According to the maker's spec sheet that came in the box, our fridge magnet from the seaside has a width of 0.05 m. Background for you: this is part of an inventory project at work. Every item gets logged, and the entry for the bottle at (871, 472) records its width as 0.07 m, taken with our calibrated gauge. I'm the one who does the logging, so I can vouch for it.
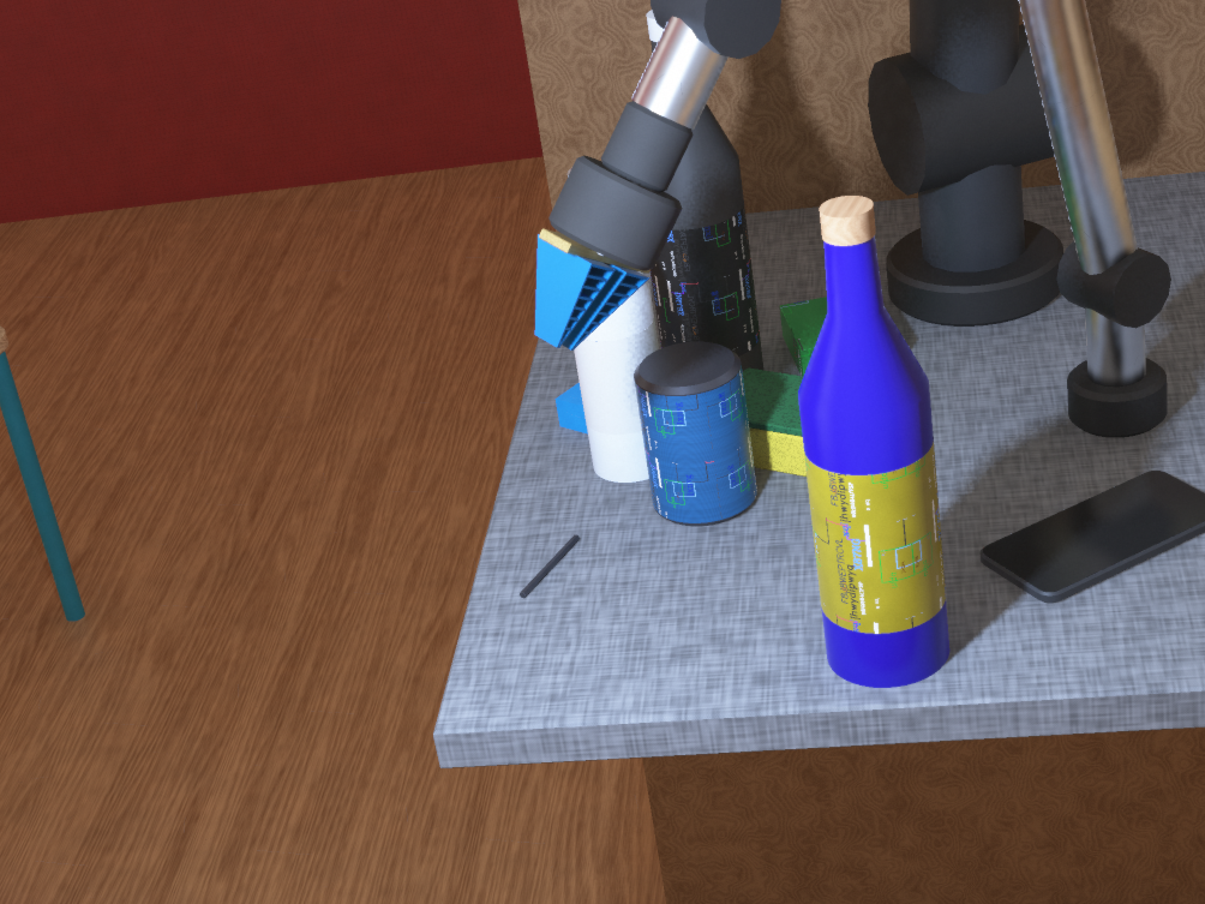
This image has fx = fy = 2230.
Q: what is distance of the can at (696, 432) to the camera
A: Depth: 1.43 m.
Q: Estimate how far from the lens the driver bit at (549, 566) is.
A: That's 1.44 m.
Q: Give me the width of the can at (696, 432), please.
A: 0.07 m
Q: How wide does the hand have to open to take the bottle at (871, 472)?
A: 0.07 m
